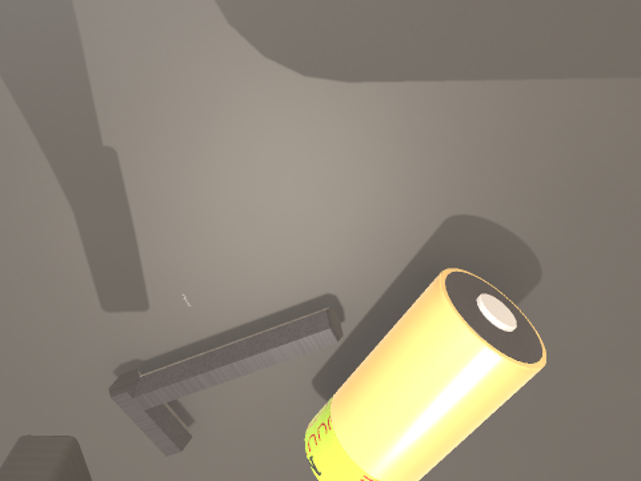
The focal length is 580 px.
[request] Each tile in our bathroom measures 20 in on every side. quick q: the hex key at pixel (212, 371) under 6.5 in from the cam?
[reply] Yes.
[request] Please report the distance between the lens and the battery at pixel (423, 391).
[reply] 4.1 in.
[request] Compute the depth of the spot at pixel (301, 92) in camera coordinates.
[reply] 4 in.
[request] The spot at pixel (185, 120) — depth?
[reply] 4.1 in.
